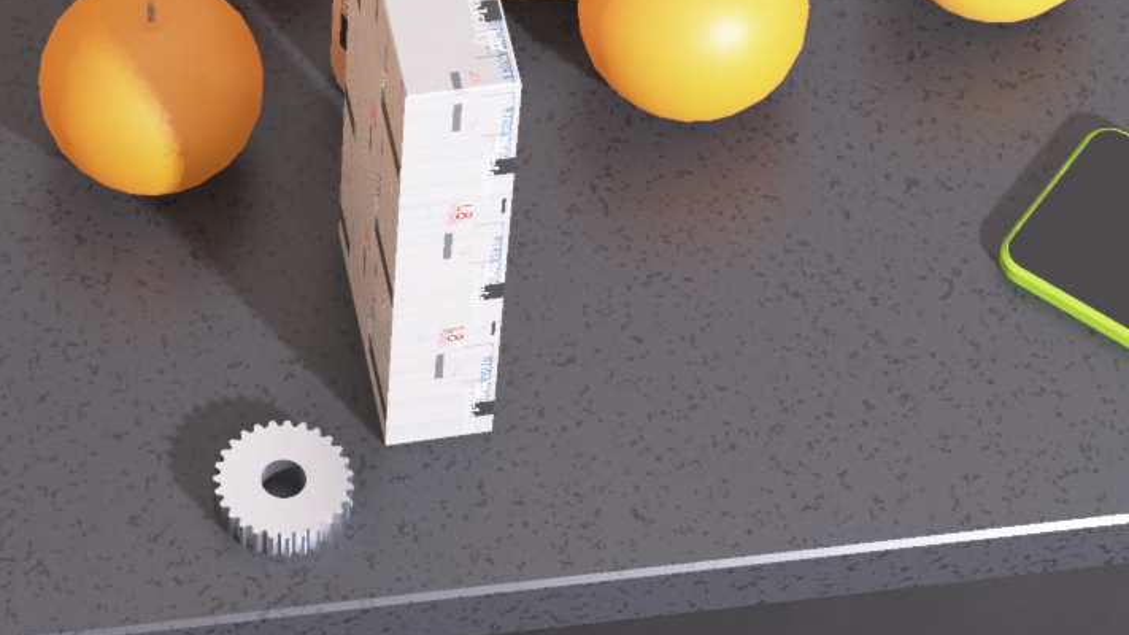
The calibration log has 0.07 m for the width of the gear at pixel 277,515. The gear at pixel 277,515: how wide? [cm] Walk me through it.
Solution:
Physical span ≈ 7.0 cm, as given
Answer: 7.0 cm
